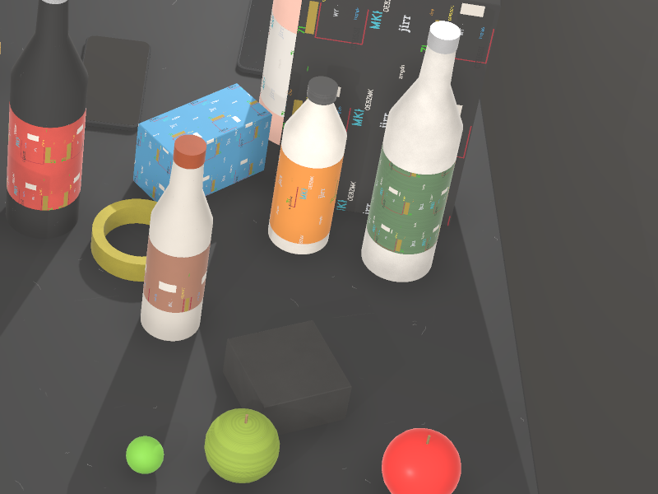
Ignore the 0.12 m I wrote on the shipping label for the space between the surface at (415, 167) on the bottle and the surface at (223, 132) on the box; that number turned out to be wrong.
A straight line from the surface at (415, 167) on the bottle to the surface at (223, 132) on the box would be 0.23 m long.
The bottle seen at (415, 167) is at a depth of 2.06 m.
